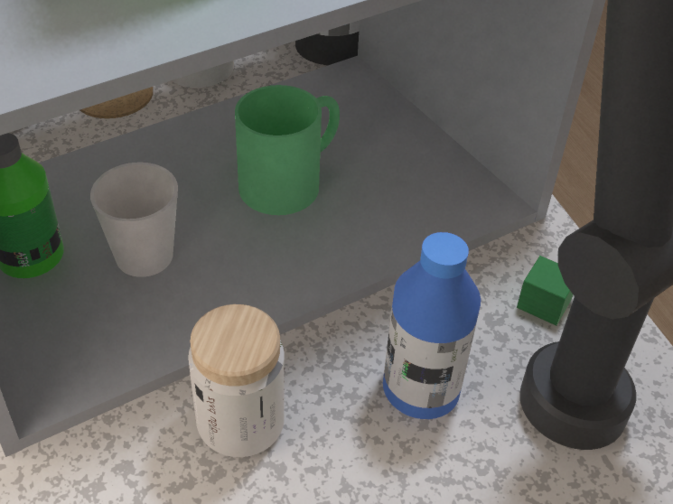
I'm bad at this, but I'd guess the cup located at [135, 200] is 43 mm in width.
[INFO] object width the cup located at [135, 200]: 62 mm
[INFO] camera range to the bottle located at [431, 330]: 584 mm
